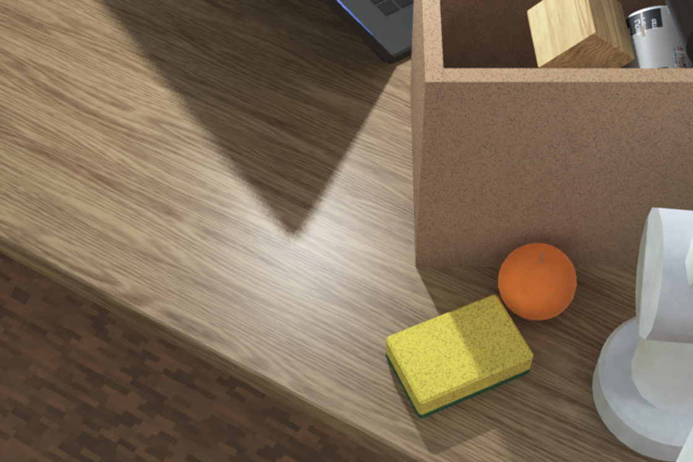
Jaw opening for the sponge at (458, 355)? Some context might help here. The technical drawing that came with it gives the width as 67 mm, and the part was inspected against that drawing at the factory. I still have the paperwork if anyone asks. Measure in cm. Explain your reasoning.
True size: about 6.7 cm (as stated)
There's nothing to calculate: the width is 6.7 cm.
